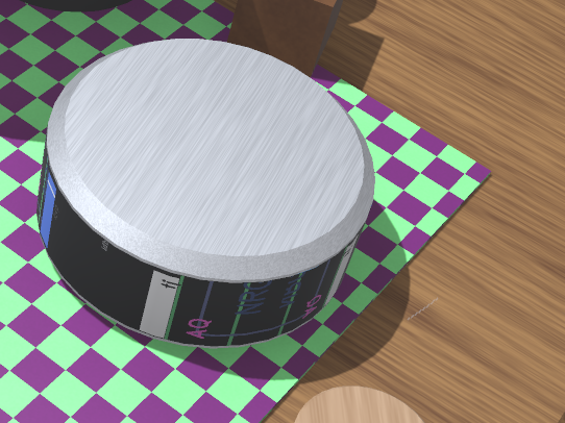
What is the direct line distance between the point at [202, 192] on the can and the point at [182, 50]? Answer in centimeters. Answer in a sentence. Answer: It comes to 5.2 centimeters.
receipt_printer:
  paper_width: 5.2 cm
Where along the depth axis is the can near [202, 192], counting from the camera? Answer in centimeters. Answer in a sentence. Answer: The depth is 35 centimeters.
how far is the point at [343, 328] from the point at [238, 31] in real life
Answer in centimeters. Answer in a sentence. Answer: It's about 10.9 centimeters.
